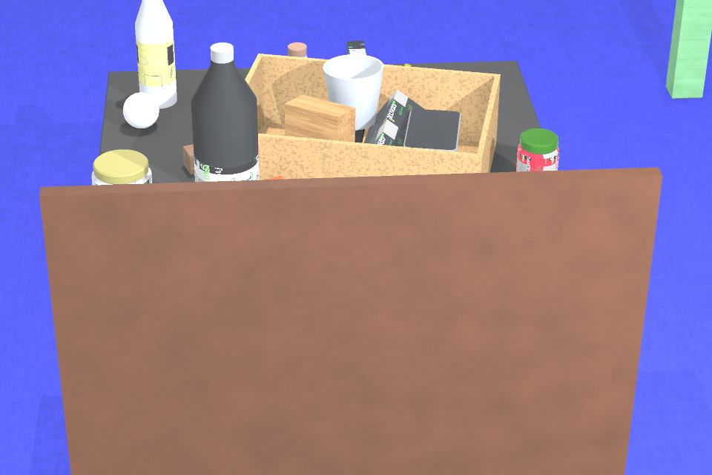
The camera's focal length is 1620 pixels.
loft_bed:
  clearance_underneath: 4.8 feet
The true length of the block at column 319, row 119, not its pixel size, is 0.4 feet.
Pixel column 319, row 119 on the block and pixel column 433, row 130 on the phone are 0.6 feet apart.
